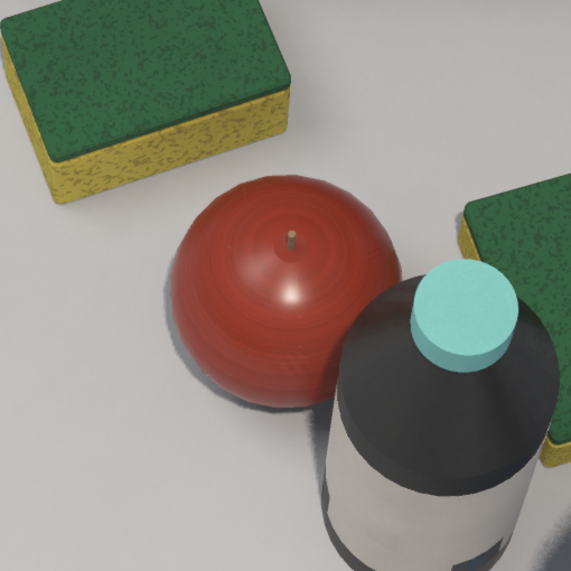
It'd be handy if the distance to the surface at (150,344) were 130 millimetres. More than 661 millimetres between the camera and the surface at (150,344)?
yes

